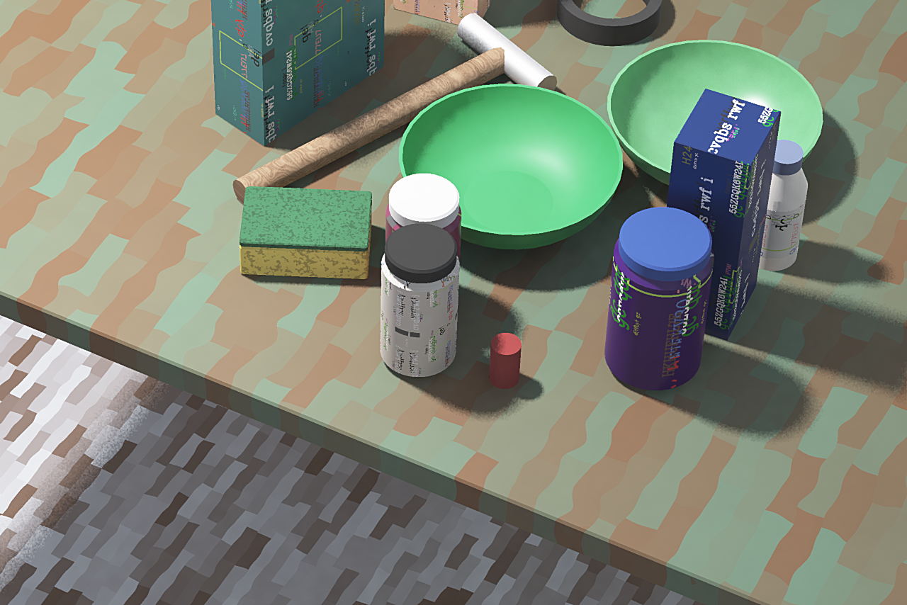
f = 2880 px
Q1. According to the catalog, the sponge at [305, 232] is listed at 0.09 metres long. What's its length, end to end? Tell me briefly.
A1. 0.09 metres, as you mentioned.

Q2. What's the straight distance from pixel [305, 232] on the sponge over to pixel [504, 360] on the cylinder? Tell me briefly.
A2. Straight line: 0.18 metres.

